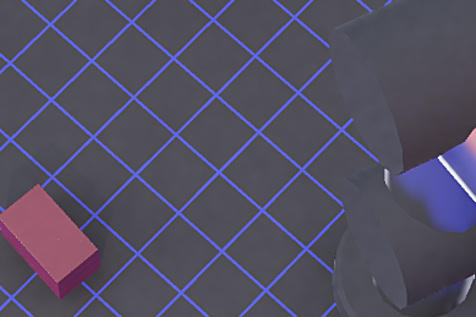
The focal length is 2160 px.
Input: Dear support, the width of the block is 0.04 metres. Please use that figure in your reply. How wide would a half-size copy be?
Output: 0.02 metres
